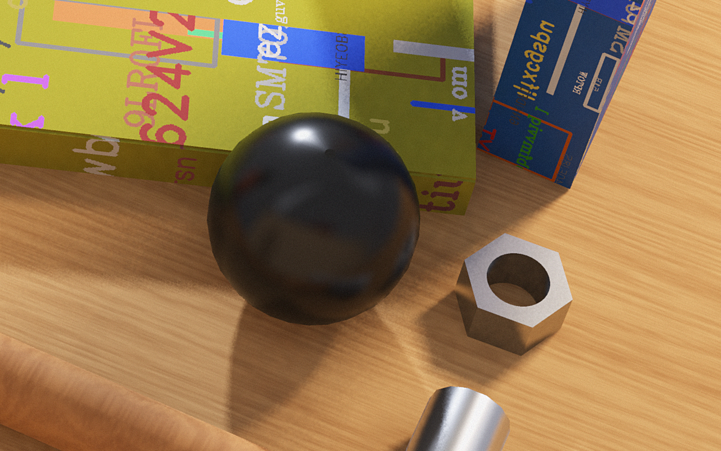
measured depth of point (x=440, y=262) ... 811 mm
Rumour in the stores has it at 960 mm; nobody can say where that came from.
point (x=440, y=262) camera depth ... 811 mm
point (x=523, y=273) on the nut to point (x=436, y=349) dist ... 40 mm
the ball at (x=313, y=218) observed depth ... 737 mm
